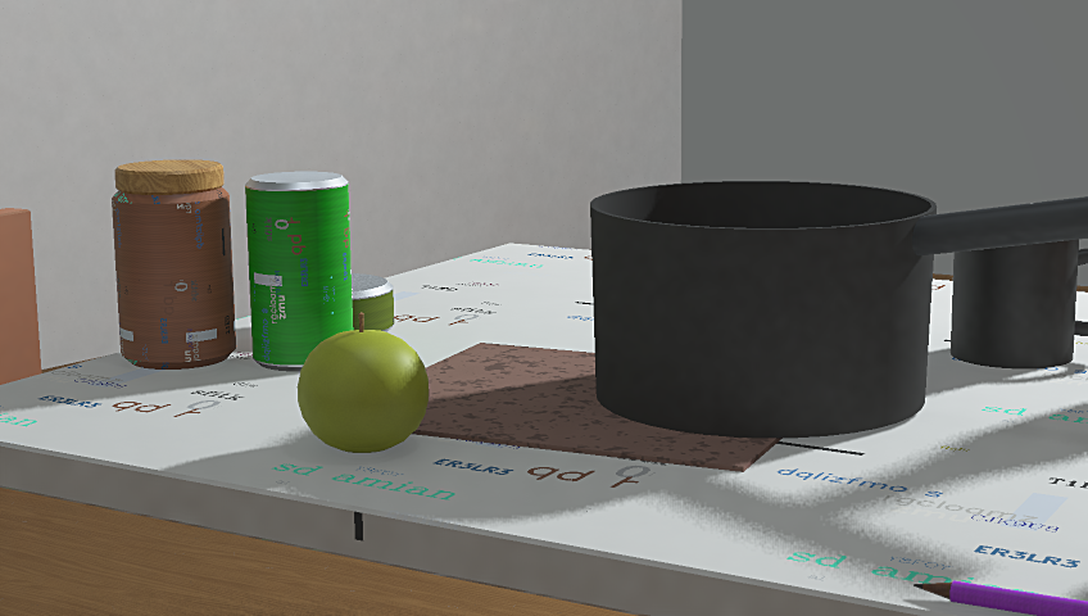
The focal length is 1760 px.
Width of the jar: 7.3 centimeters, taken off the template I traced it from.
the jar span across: 7.3 centimeters
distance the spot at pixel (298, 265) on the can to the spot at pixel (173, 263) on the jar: 8 centimeters
